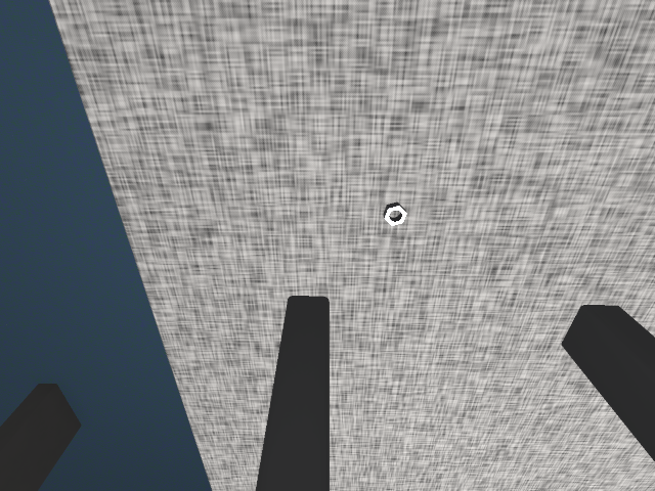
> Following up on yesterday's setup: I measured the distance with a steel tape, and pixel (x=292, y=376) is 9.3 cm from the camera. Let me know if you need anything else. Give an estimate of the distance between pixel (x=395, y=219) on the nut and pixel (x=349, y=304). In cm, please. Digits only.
9.8
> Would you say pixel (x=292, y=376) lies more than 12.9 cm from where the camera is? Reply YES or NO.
NO
